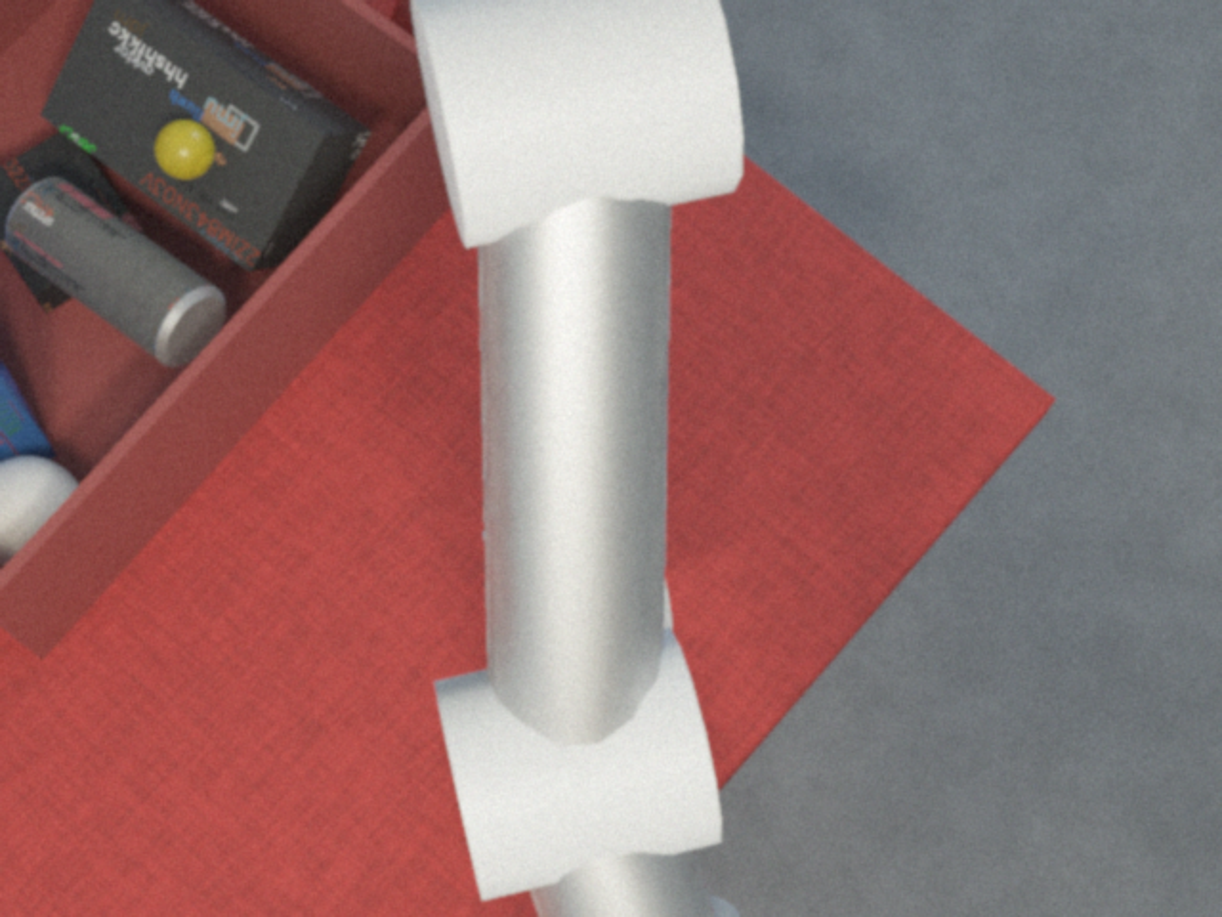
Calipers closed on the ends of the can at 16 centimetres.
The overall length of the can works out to 16 centimetres.
